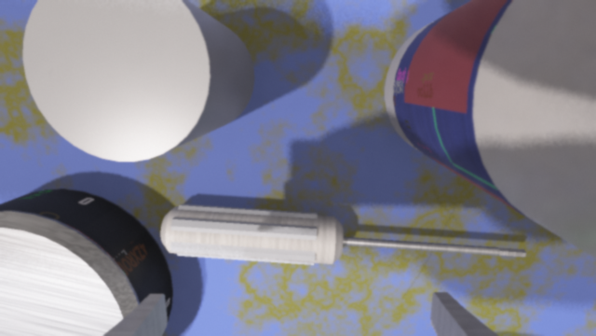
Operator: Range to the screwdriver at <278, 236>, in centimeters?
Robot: Approximately 13 cm
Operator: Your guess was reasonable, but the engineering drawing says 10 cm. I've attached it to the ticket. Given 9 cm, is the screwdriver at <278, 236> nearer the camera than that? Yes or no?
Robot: No
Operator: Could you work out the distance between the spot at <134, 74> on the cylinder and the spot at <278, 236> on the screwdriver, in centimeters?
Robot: Approximately 6 cm
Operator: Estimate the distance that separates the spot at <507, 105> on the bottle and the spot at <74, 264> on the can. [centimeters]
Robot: Approximately 10 cm
